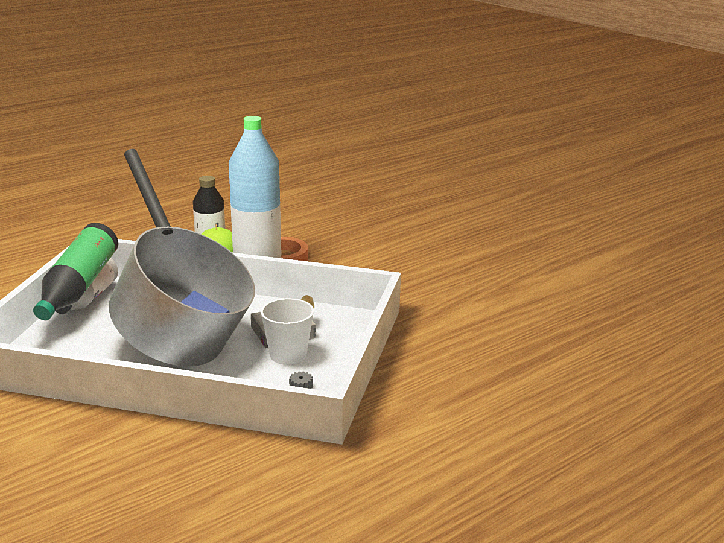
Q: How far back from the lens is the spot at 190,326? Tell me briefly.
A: 1.4 m, roughly.
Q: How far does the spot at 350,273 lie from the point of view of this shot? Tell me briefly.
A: I'd say 1.6 m.
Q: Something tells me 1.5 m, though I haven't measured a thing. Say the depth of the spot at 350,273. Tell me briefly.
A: It's about 1.6 m away.
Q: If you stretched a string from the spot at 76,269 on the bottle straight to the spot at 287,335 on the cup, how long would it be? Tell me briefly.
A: Somewhere around 0.4 m.
